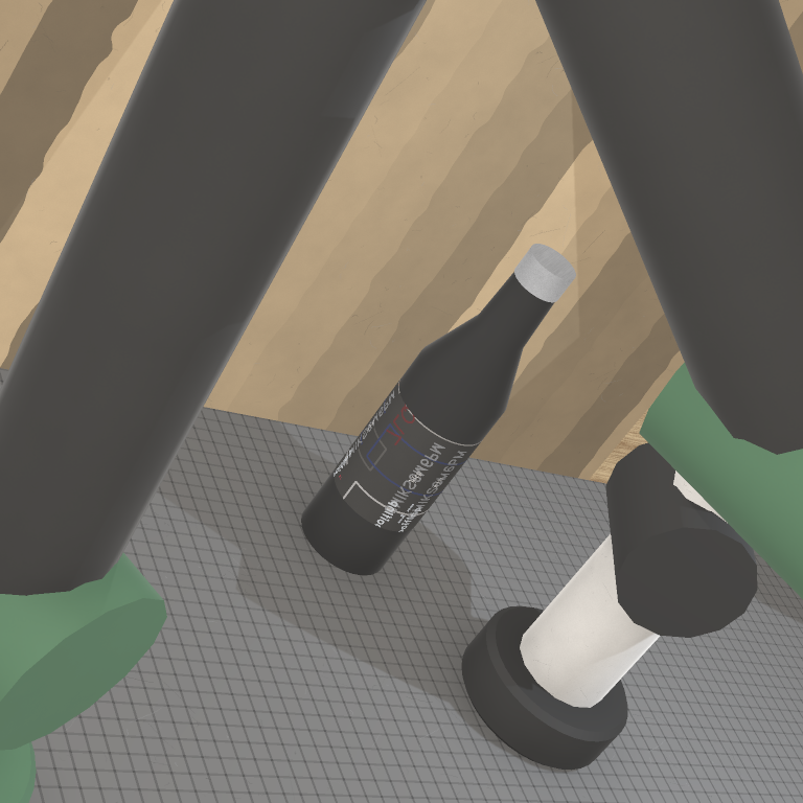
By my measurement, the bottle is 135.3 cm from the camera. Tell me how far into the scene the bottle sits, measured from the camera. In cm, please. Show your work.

Depth = 135.3 cm (your figure)
So the depth is 135.3 cm.
